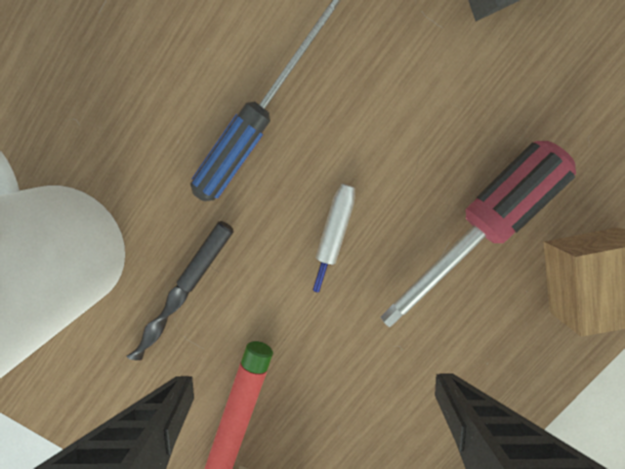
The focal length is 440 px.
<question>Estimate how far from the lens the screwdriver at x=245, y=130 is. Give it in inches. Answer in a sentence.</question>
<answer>I'd say 8 in.</answer>
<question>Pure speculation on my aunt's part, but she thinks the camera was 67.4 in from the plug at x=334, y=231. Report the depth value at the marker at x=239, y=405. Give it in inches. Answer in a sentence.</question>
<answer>It's about 9.2 in away.</answer>
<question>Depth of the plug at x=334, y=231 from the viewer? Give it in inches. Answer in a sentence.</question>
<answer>The depth is 8.5 in.</answer>
